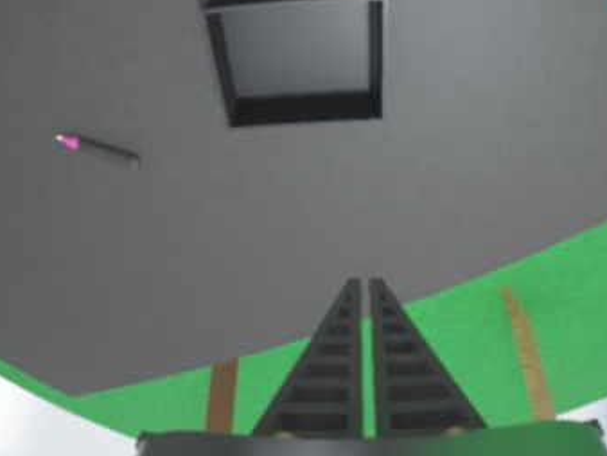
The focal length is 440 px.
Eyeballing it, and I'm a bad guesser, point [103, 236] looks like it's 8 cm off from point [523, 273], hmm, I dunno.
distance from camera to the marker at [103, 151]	43 cm
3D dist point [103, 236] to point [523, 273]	170 cm
